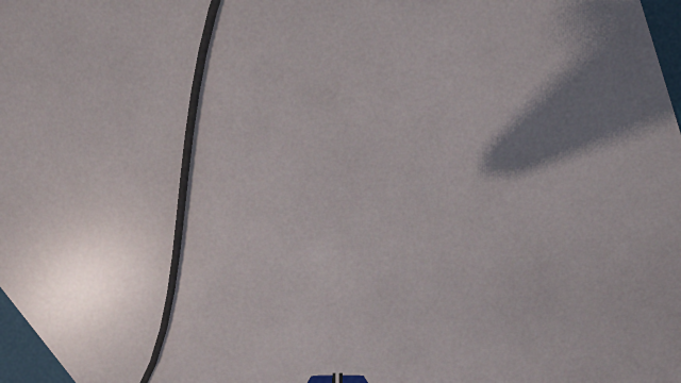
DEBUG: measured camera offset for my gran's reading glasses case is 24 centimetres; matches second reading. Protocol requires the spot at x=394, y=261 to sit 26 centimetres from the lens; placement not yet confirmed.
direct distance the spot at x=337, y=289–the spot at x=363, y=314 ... 1.6 centimetres
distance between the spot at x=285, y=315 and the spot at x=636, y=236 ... 14.8 centimetres
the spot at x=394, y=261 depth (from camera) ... 19.1 centimetres
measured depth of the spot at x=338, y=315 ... 19.9 centimetres
